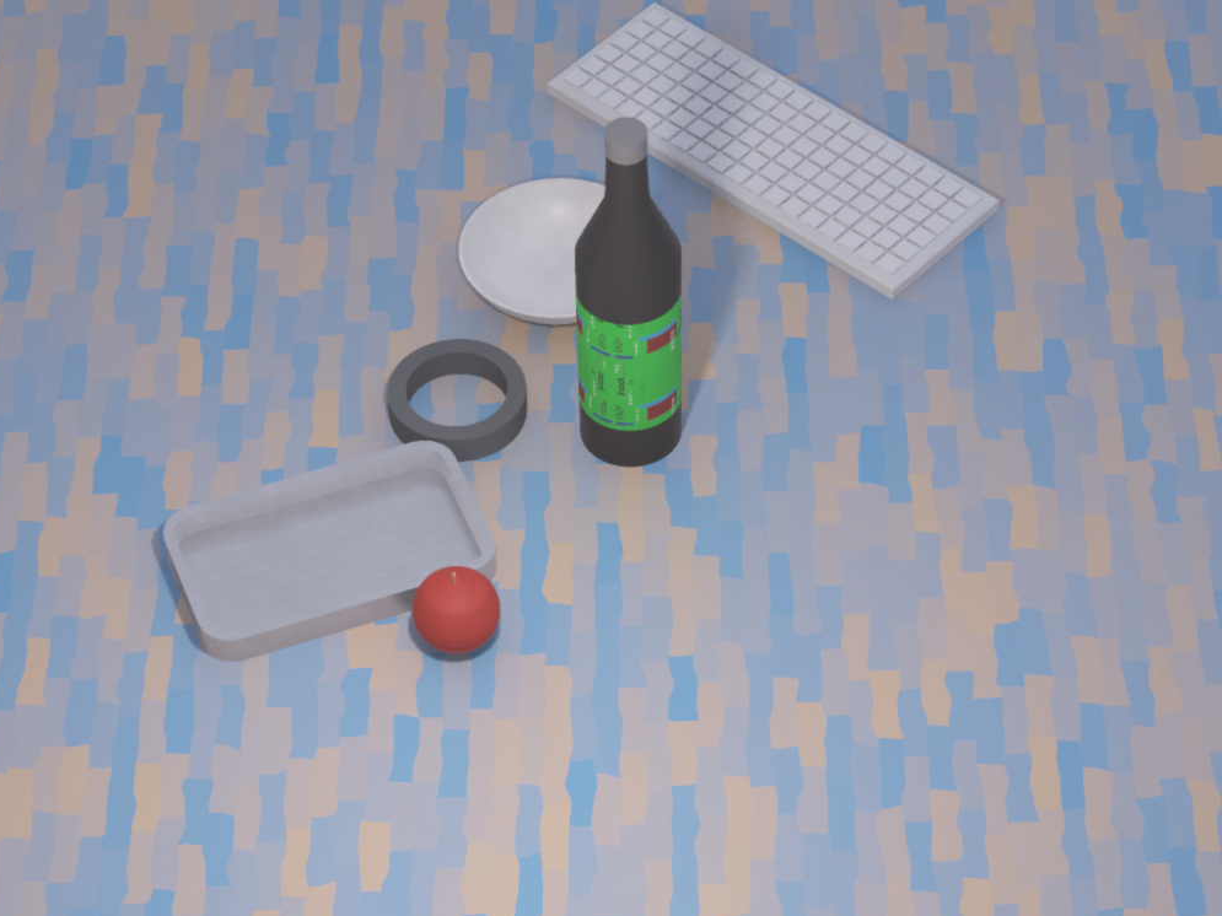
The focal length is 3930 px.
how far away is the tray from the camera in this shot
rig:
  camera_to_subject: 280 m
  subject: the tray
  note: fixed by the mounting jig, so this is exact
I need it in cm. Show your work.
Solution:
280 m can't be right, so I'll go by the picture.
Real size ~ 22.5 cm
Opposite edges: (181, 593), (478, 505)
Size in the image = sqrt((478 - 181)**2 + (593 - 505)**2) = 310 px
Distance from the camera = focal length * real size / size in the image = 3930 * 22.5 / 310 = 285.2 cm
